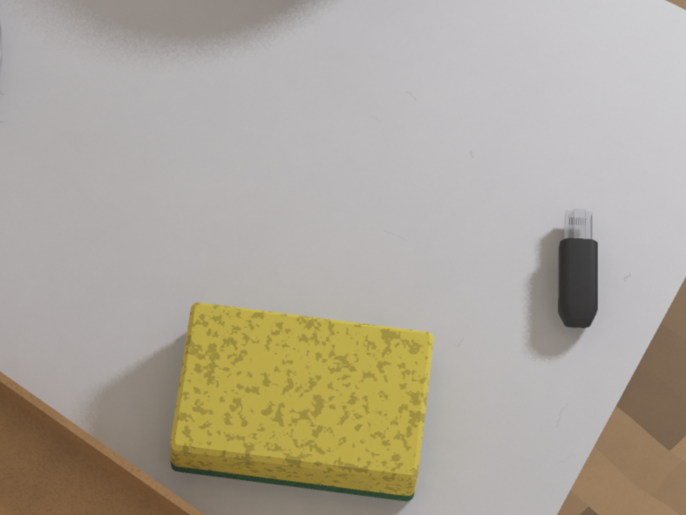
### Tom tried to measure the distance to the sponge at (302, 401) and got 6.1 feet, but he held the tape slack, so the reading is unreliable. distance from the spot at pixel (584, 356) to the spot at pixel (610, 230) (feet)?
0.2 feet

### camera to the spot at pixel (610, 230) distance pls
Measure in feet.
4.7 feet

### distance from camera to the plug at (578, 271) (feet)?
4.7 feet

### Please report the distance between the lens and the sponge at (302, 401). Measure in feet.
4.5 feet

